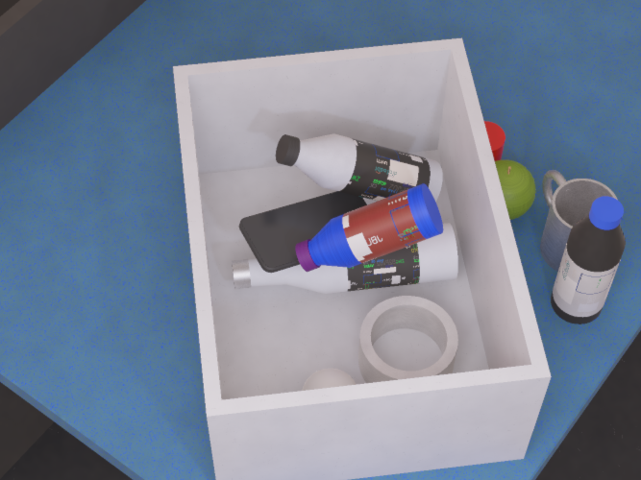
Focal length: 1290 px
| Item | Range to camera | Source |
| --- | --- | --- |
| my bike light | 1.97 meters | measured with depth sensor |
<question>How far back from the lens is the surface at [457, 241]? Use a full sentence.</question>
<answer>The depth at the surface at [457, 241] is 1.4 meters.</answer>
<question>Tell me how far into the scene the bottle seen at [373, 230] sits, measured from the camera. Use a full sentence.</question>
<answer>The camera is separated from the bottle seen at [373, 230] by 1.22 meters.</answer>
